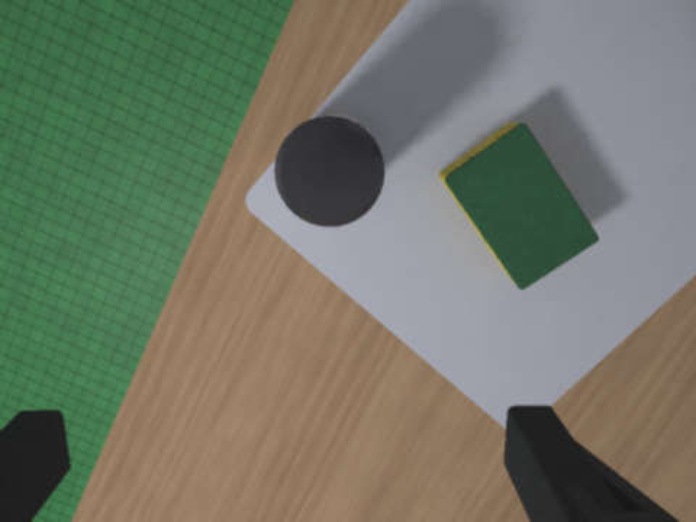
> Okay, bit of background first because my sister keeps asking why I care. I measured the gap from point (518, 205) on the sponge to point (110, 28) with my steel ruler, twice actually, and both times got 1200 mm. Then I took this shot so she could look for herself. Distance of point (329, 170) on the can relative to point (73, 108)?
The segment joining point (329, 170) on the can and point (73, 108) has a length of 1231 mm.
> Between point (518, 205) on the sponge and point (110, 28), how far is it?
A string stretched from point (518, 205) on the sponge to point (110, 28) would measure 1200 mm.
